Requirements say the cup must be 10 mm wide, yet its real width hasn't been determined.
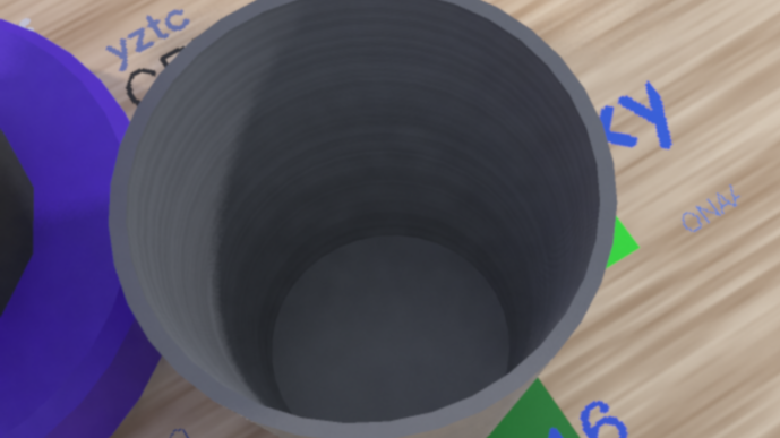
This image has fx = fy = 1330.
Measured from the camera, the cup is 315 mm away.
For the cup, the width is 88 mm.
